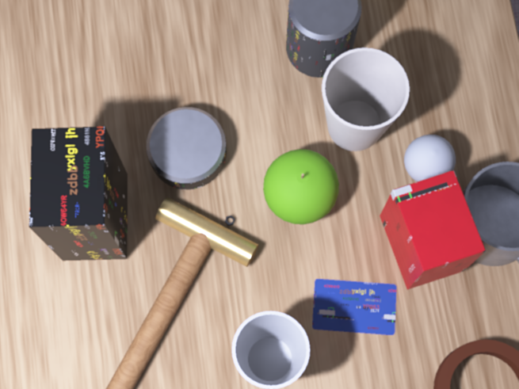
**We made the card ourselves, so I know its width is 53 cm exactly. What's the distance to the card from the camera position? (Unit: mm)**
~1049 mm

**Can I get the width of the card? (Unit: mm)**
53 cm can't be right. It looks like about 53 mm.

